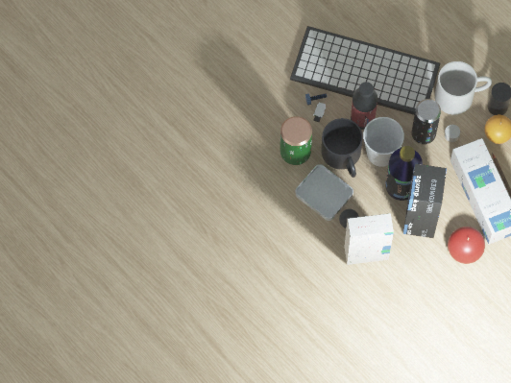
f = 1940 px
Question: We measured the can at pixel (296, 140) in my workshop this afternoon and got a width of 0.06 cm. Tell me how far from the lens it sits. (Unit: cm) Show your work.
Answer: 0.06 cm can't be right, so I'll go by the picture.
Real span ~ 6.4 cm
Edges: (280, 140), (311, 140)
Span in pixels = 311 - 280 = 31 px
Distance from the camera = focal length * real span / span in pixels = 1940 * 6.4 / 31 = 400.5 cm
